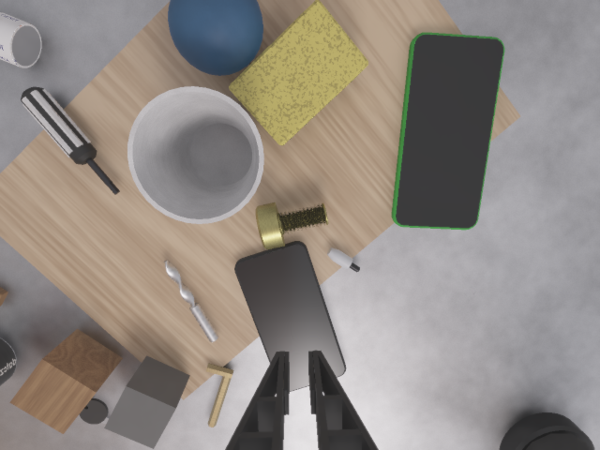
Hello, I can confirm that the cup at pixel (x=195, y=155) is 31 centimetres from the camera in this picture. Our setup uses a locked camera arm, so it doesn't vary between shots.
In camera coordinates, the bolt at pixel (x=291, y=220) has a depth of 30.3 centimetres.
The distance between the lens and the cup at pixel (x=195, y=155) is 31 centimetres.
